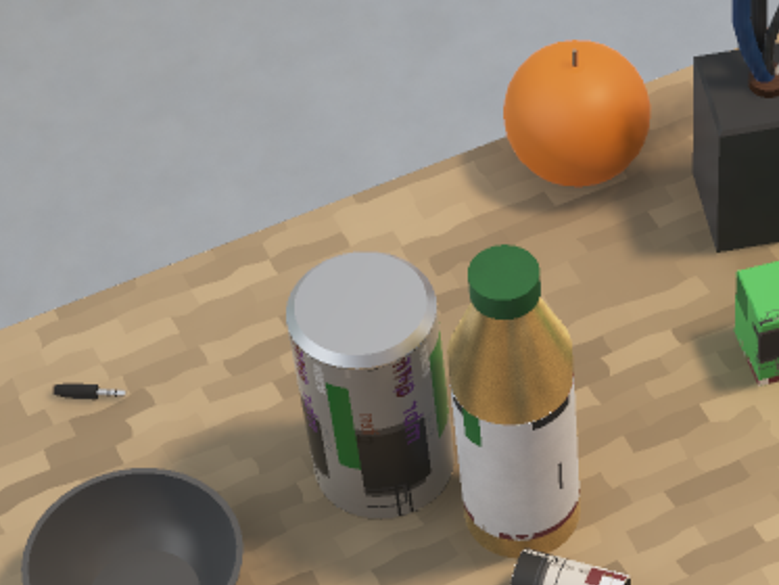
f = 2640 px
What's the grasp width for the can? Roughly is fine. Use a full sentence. The physical width of the can comes out to 6 cm.
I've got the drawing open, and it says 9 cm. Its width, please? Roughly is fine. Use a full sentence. For the can, the width is 9 cm.
